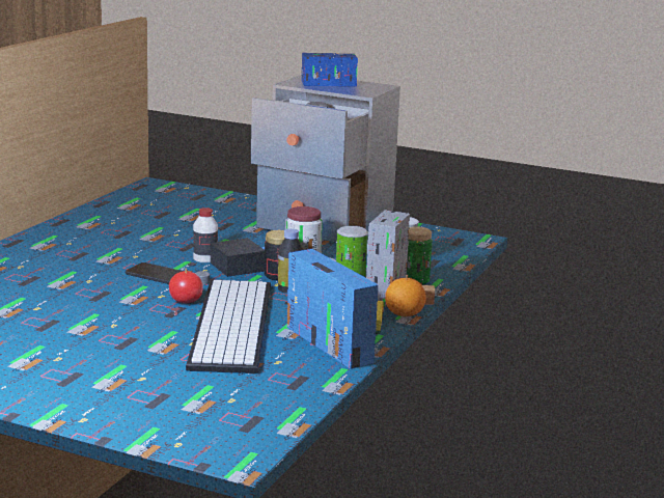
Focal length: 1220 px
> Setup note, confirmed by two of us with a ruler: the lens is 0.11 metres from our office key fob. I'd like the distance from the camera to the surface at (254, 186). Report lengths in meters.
6.43
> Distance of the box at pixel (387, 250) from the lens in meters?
2.5
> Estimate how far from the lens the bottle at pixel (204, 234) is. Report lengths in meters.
2.73
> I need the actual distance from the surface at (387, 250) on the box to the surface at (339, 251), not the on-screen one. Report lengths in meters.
0.15
